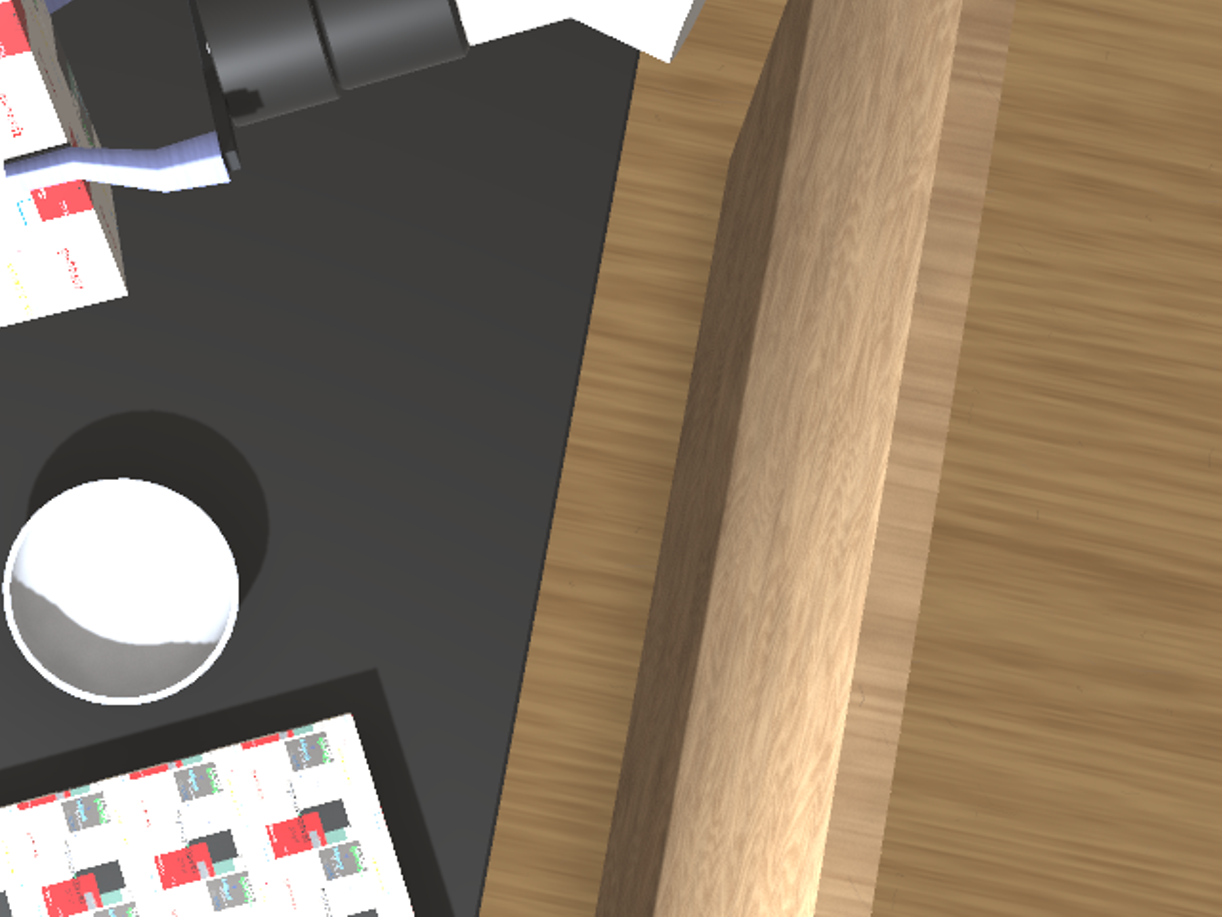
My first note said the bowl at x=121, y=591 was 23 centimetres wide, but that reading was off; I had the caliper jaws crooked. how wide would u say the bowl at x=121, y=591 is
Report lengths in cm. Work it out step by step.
Distance from the camera ≈ 247.6 cm
Endpoints: (4, 592), (237, 592)
Span in the image = 237 - 4 = 233 px
Focal length ≈ 5450 px
Actual span = distance from the camera × span in the image / focal length = 247.6 × 233 / 5450 = 10.6 cm
